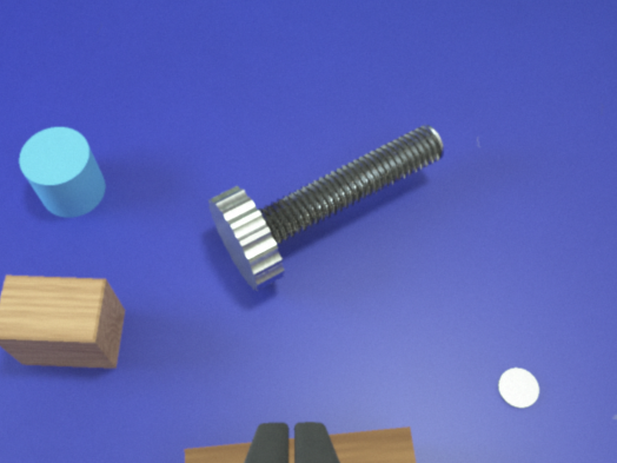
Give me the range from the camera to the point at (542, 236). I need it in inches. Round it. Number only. 14
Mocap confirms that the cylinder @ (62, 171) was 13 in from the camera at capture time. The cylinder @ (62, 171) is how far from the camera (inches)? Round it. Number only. 13
